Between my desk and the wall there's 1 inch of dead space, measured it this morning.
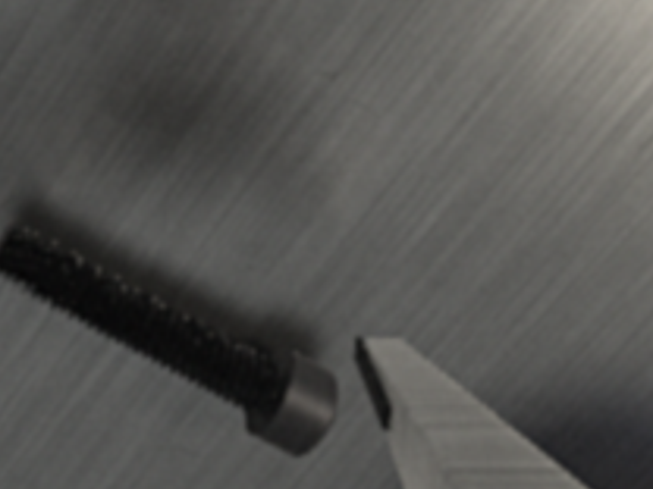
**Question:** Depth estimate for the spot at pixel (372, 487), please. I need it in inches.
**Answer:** 7.5

